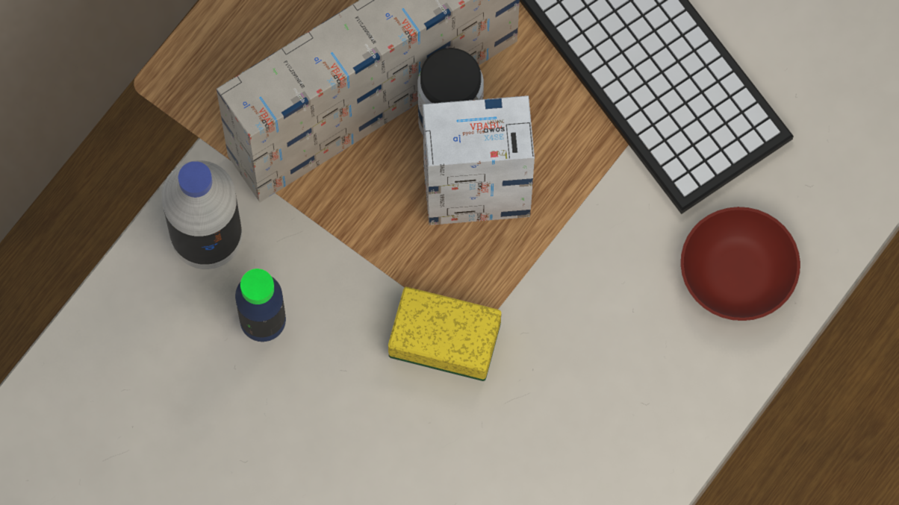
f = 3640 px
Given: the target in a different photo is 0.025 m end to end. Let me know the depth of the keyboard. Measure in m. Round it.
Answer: 3.4 m
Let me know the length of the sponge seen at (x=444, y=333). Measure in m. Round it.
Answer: 0.1 m
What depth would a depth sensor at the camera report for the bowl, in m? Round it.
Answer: 3.4 m
